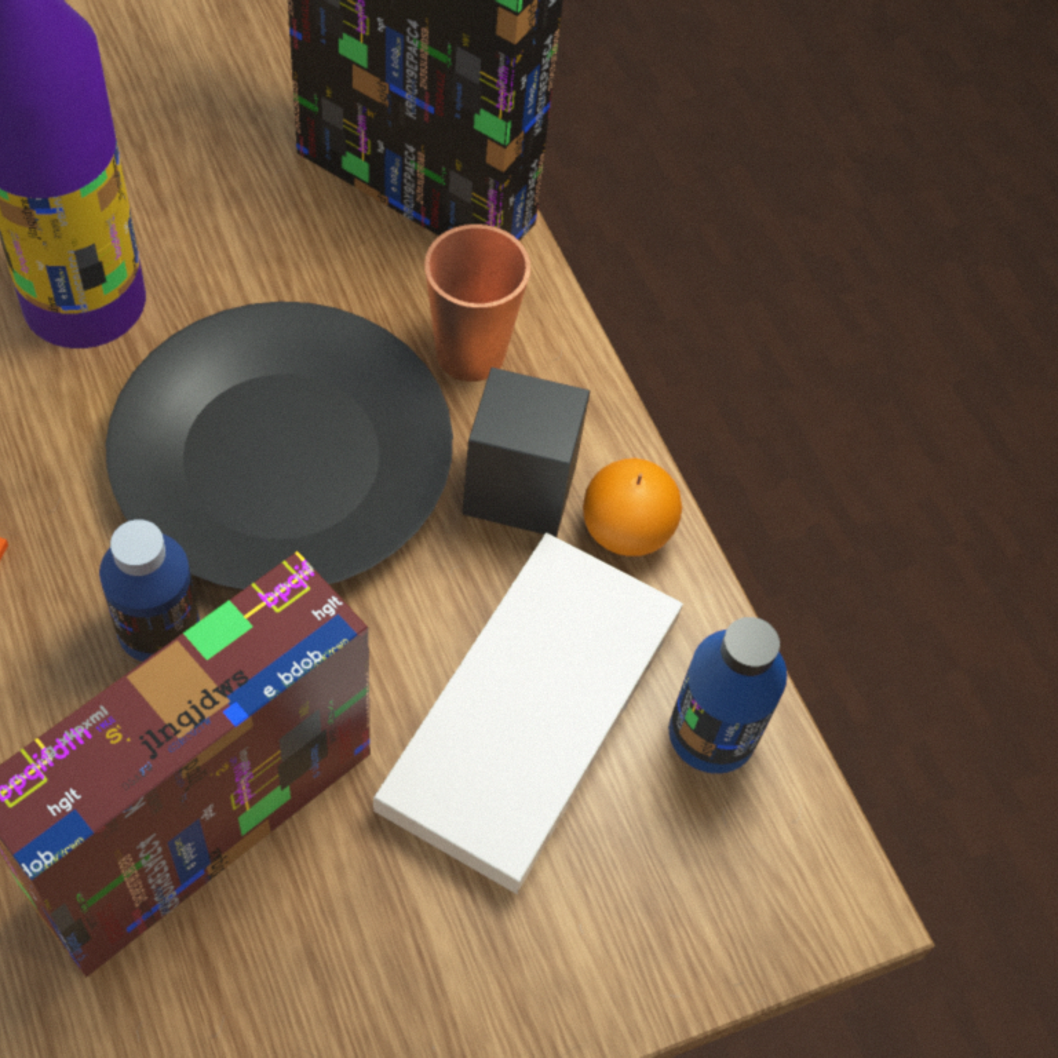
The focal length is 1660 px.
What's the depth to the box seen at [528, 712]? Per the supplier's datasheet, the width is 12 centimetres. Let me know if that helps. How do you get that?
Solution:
Physical span = 12.0 cm (your figure)
Opposite edges: (459, 667), (599, 749)
Span in pixels = √((599 - 459)² + (749 - 667)²) = 162 px
Depth = focal length · physical span / span in pixels = 1660 · 12.0 / 162 = 123.0 cm
